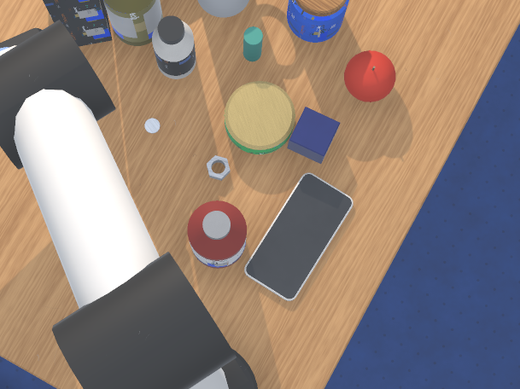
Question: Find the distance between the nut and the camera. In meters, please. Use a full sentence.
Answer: The distance from the camera to the nut is 1.26 m.

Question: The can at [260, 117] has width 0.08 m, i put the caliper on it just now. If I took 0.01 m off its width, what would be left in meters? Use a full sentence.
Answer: It works out to 0.07 m.

